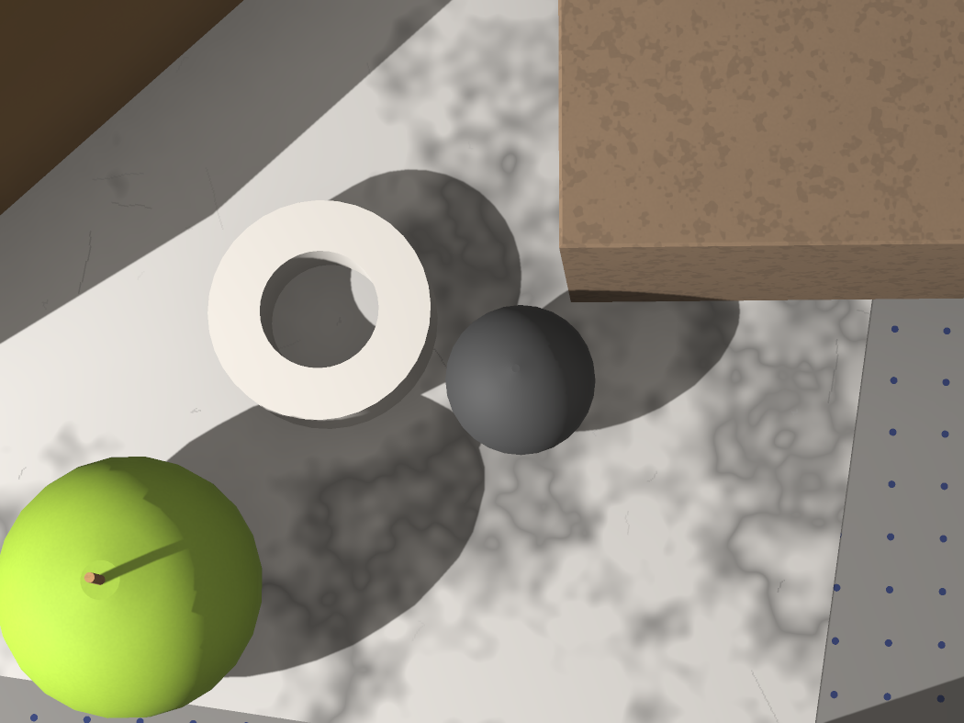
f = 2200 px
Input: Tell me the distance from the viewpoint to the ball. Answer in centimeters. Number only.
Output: 56.6
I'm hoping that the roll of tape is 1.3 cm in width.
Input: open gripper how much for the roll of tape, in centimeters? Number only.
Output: 5.9
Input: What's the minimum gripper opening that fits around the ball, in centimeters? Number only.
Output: 3.9
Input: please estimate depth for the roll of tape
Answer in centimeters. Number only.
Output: 59.3
